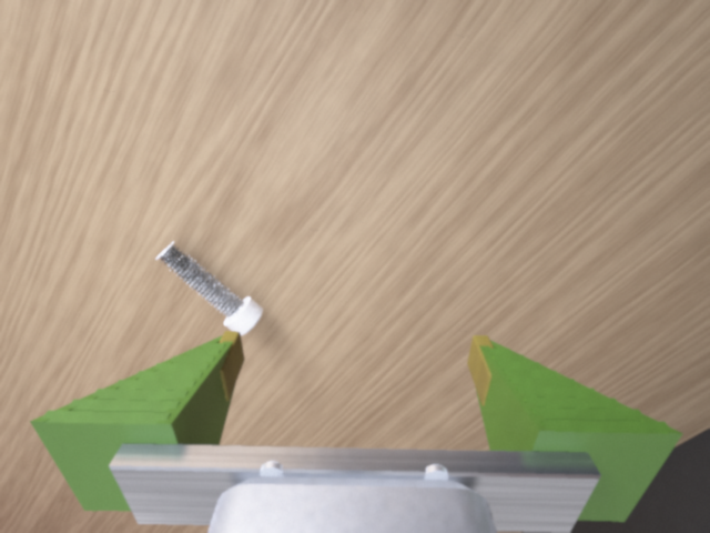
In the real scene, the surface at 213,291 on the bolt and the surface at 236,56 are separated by 172 mm, point to point.
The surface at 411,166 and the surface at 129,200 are 218 mm apart.
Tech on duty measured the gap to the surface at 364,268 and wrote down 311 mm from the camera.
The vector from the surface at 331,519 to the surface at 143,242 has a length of 295 mm.
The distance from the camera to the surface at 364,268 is 311 mm.
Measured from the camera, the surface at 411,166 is 271 mm away.
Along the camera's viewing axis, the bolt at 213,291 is 297 mm out.
